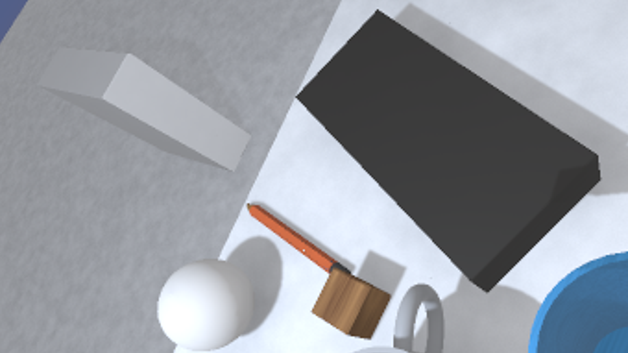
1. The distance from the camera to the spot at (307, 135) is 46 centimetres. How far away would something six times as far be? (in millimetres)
2760 millimeters
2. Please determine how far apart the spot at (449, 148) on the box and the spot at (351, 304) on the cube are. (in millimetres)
130 millimeters
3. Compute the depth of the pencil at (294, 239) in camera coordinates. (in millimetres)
400 millimeters
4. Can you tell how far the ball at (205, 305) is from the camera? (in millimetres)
356 millimeters
